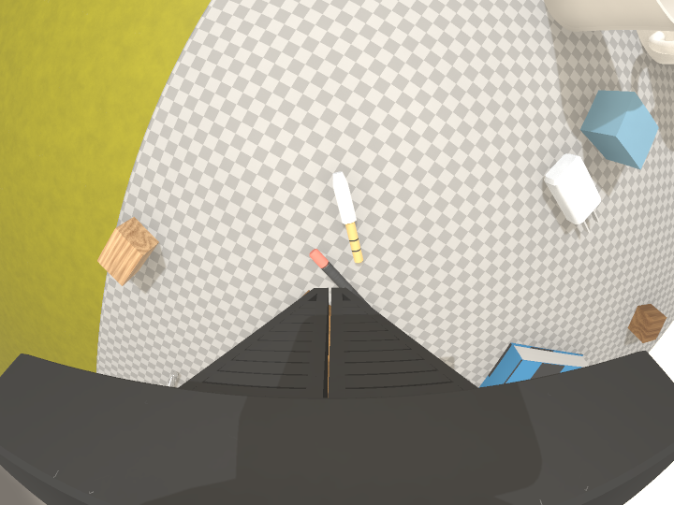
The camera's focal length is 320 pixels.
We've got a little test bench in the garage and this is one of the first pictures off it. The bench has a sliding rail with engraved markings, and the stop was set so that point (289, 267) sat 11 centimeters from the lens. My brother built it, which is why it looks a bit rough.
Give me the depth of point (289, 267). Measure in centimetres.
11 centimeters
